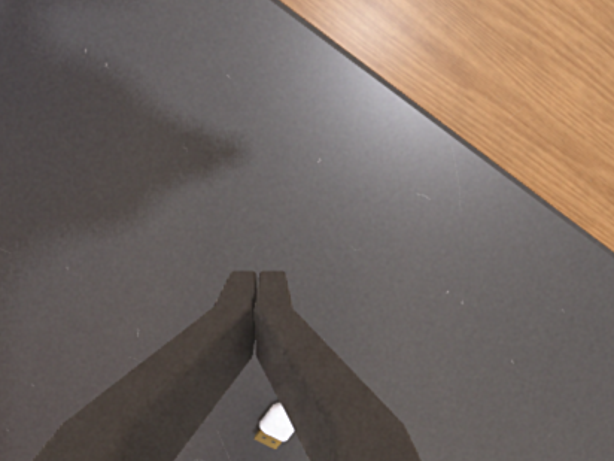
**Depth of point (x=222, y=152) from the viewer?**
~239 mm

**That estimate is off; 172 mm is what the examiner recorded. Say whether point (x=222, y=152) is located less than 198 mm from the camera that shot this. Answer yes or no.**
yes

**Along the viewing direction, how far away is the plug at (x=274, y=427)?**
~209 mm

